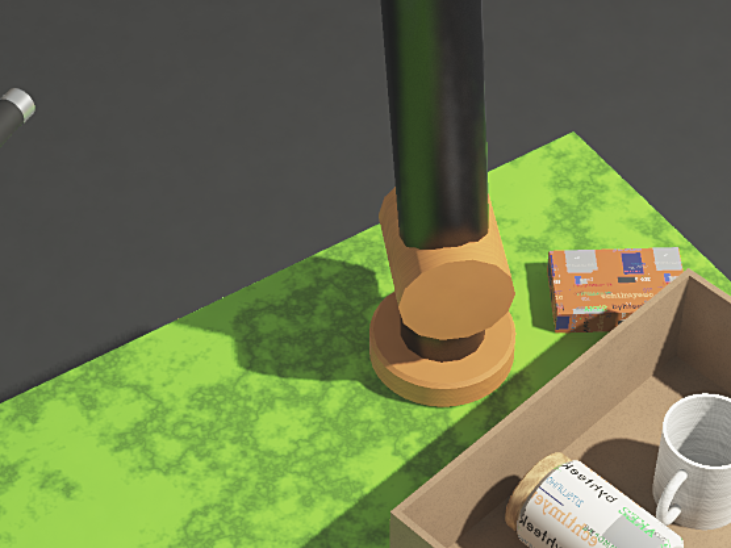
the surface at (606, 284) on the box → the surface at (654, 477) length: 0.7 feet
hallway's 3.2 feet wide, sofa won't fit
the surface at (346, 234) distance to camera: 10.4 feet
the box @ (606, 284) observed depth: 6.8 feet
